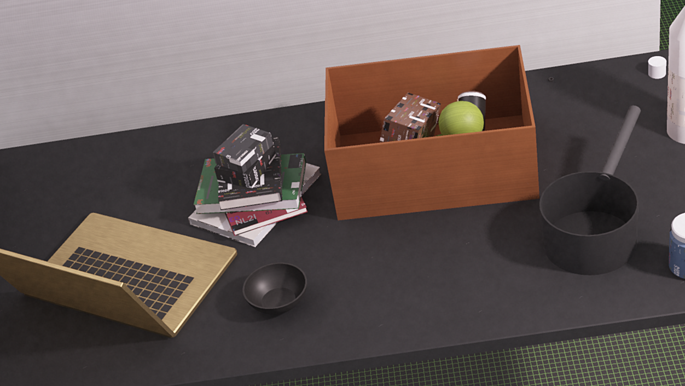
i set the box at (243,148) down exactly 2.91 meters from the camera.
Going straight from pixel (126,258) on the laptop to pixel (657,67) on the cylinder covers 1.34 meters.
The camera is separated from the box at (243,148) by 2.91 meters.
